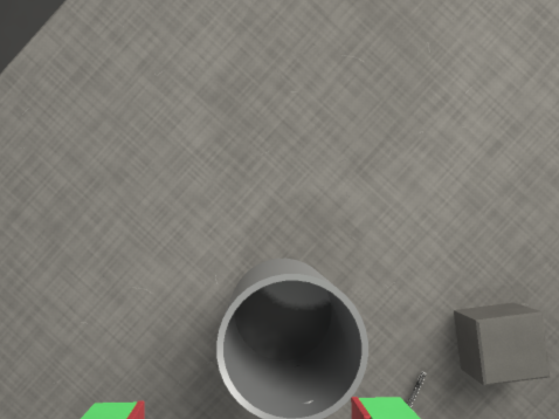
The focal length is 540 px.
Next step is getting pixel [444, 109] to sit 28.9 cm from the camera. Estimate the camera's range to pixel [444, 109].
35.9 cm
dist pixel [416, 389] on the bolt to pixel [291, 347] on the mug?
8.5 cm
